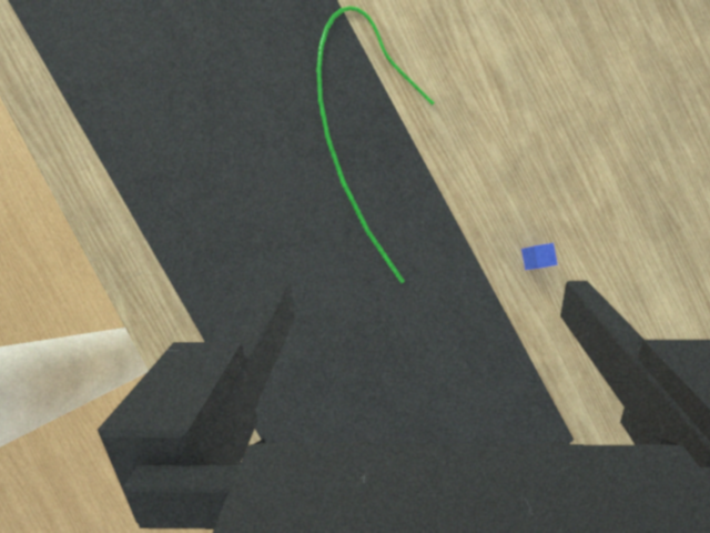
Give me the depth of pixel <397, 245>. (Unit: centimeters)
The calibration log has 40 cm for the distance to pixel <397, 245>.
40 cm.
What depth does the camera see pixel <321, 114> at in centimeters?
~39.9 cm.
